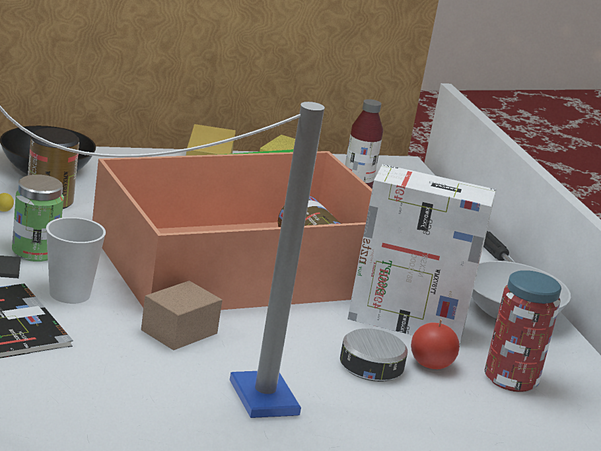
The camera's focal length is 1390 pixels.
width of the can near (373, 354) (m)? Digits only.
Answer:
0.08
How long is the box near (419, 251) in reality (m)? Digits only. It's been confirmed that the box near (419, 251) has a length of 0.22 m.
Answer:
0.22
